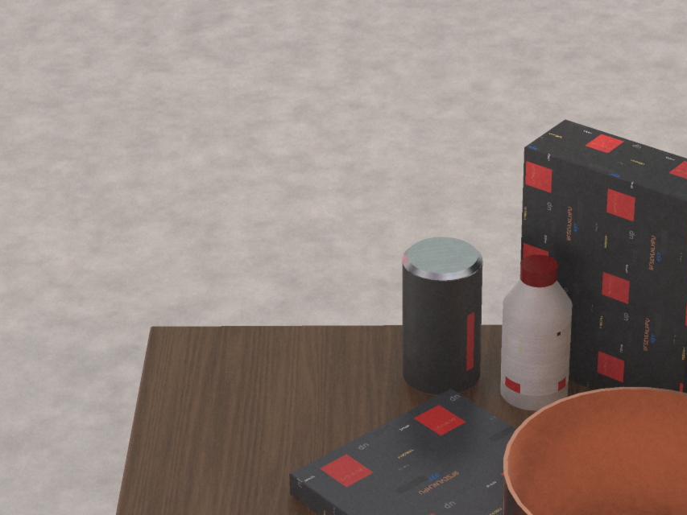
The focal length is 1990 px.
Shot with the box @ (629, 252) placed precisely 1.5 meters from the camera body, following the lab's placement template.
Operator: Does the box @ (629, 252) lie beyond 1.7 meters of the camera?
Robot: no
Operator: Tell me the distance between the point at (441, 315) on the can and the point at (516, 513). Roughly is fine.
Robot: 0.3 meters
